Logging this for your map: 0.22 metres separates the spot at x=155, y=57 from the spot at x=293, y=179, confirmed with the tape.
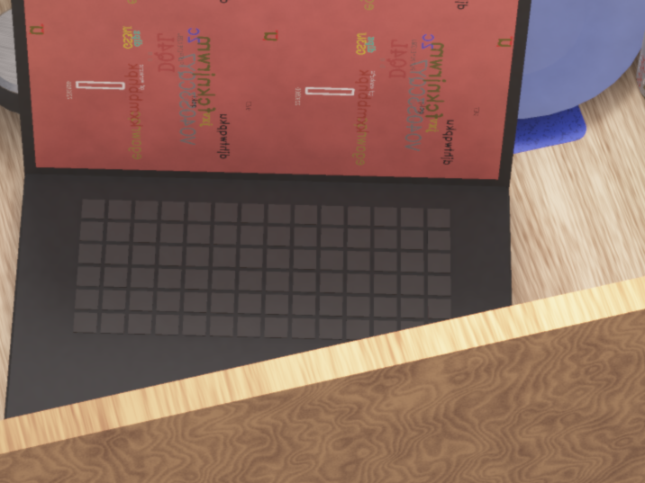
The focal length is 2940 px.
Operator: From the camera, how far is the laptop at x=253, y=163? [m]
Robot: approximately 2.91 metres
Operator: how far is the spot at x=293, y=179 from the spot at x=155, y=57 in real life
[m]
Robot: 0.22 metres
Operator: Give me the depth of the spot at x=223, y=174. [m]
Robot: approximately 2.93 metres
